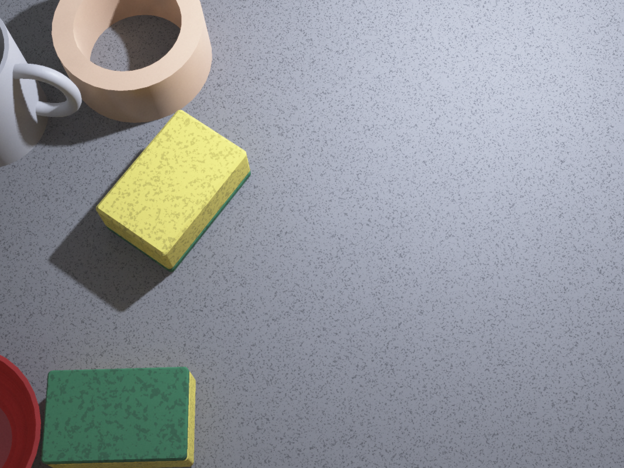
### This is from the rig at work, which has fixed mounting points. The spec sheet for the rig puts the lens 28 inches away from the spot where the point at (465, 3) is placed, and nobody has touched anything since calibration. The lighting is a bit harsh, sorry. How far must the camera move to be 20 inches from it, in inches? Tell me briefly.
That comes to 8 inches.

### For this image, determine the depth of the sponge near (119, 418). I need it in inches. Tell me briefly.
The z-distance from the camera to the sponge near (119, 418) is 23.1 inches.

